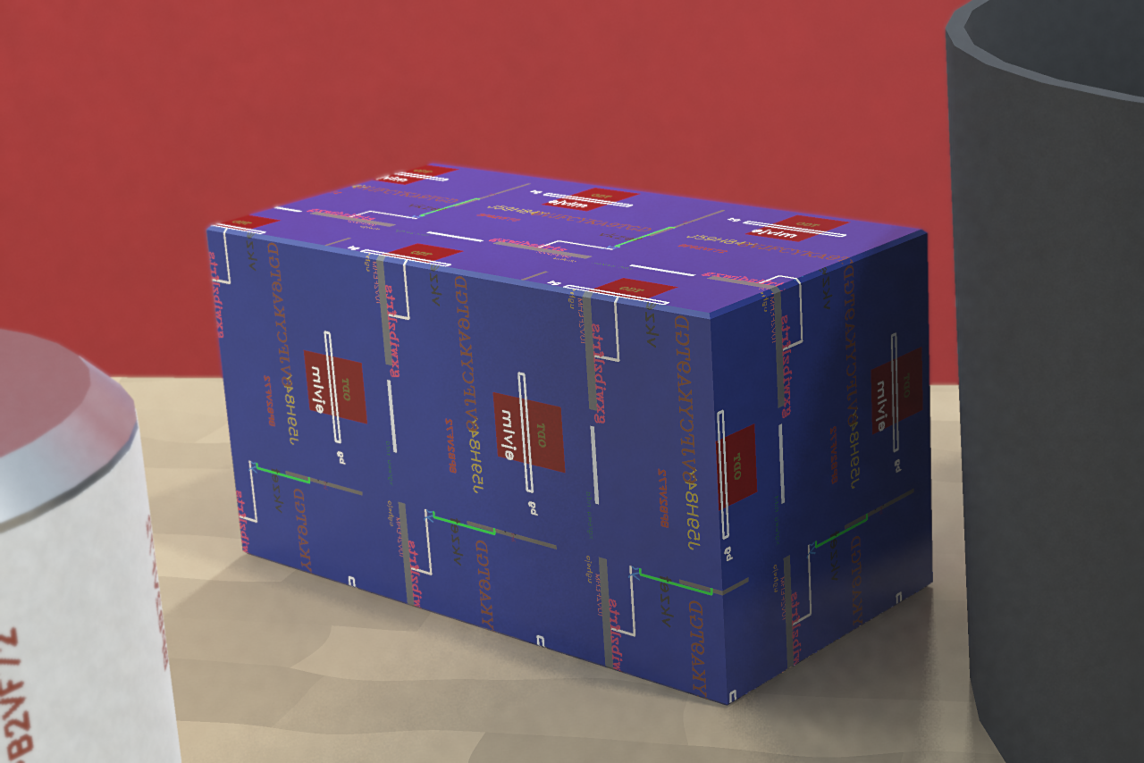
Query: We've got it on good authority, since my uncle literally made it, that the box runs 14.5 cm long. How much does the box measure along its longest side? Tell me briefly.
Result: 14.5 cm.
